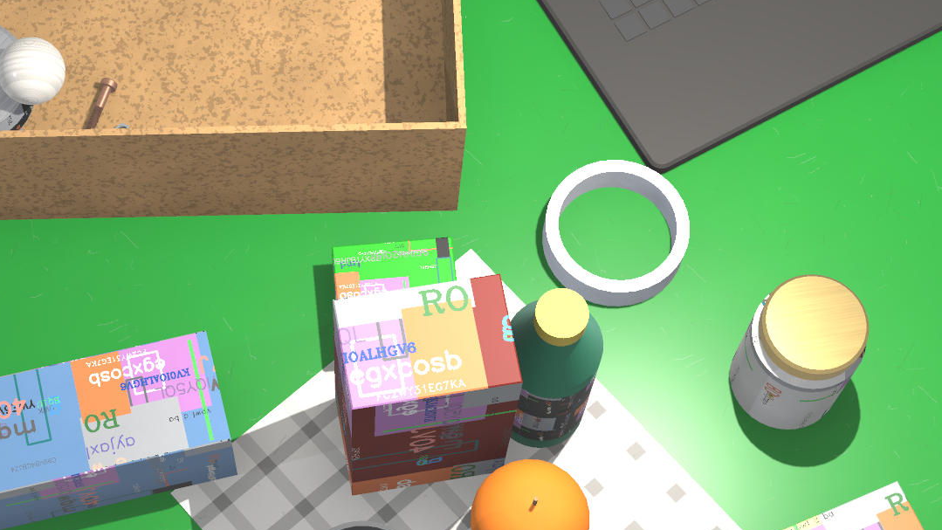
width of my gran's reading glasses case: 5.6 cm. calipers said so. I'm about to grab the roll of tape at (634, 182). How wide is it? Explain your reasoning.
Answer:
Distance: about 131.7 cm
Edge pixels: (546, 218), (686, 248)
Span in pixels = sqrt((686 - 546)^2 + (248 - 218)^2) = 143 px
Focal length: about 2060 px
Physical span = distance * span in pixels / focal length = 131.7 * 143 / 2060 = 9.1 cm
